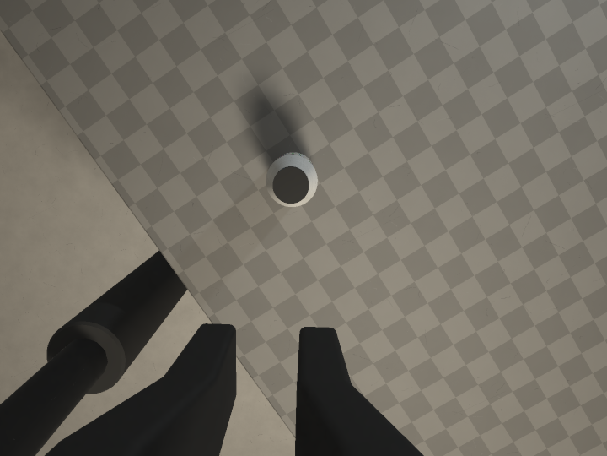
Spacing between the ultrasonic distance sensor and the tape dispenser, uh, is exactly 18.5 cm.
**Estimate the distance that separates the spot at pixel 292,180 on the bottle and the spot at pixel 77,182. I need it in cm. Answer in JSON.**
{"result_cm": 120.3}

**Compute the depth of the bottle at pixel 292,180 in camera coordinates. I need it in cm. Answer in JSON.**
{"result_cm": 37}

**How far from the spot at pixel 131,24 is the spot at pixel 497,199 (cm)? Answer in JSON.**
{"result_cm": 43.3}

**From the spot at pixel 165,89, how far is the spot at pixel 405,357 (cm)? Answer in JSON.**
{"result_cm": 40.7}

